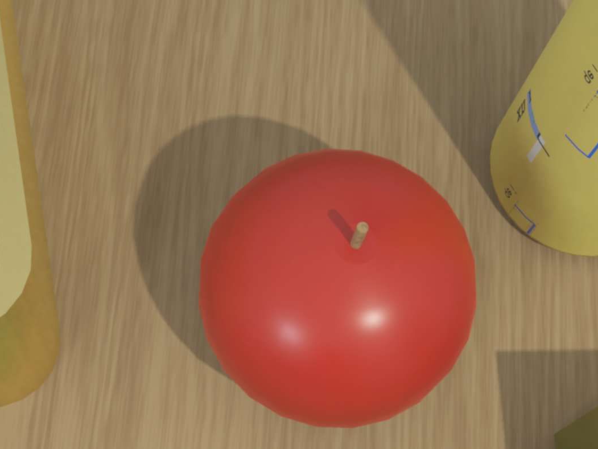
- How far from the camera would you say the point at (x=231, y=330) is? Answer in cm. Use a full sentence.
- The camera sees the point at (x=231, y=330) at a depth of 26.5 cm.
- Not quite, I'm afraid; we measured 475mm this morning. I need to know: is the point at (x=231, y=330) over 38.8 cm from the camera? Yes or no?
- yes
